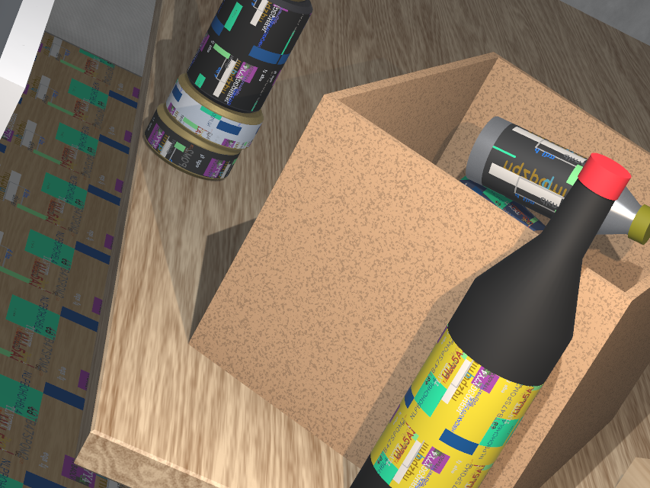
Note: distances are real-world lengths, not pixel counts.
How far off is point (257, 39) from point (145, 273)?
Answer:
0.28 m
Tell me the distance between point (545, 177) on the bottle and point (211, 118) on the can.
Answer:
0.32 m
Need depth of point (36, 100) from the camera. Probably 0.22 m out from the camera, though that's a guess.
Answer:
4.19 m
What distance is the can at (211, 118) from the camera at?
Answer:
1.75 m
